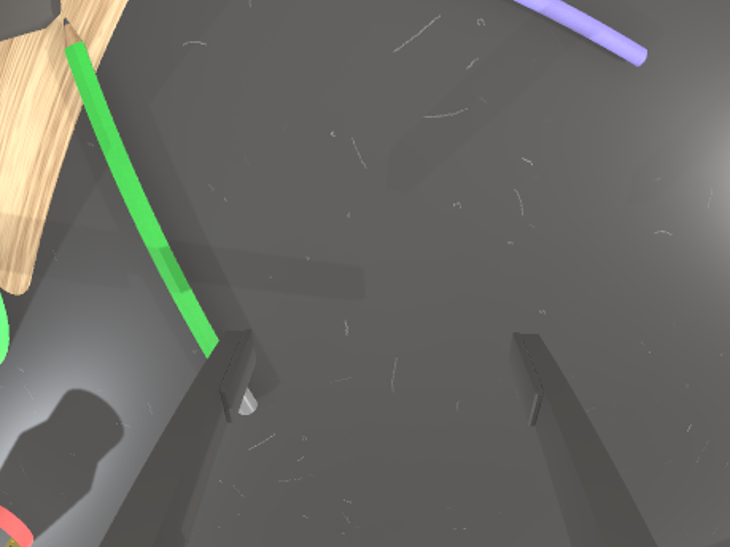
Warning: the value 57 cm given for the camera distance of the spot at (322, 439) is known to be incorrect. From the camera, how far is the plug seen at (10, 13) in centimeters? 11.4
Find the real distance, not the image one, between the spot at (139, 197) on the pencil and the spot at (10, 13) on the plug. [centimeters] 7.8
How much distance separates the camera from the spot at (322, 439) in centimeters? 18.7
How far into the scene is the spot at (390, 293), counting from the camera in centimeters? 15.7
